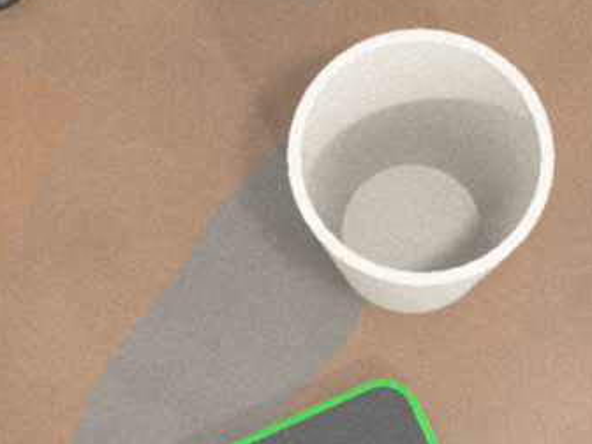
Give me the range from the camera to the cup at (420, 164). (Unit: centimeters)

Depth: 57.5 centimetres.

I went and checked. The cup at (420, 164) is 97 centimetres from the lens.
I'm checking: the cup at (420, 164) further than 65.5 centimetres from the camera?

Yes

